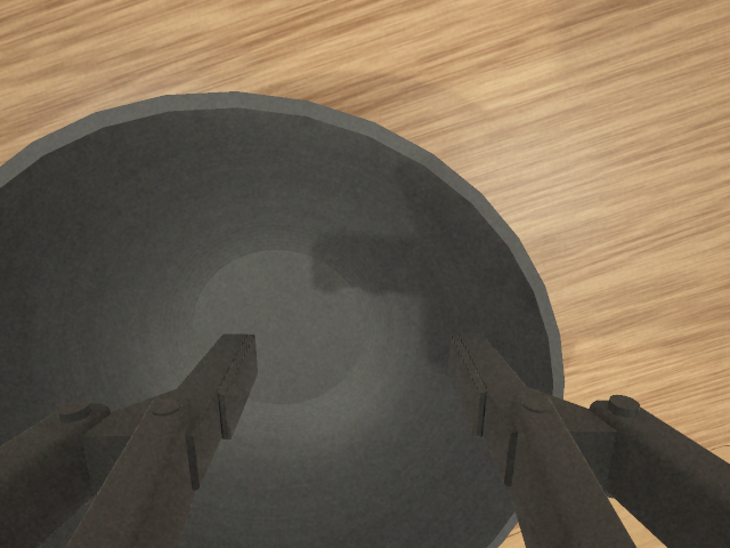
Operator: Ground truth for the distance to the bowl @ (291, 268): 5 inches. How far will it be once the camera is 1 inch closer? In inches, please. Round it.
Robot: 4 inches
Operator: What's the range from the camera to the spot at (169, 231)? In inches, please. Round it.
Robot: about 4 inches
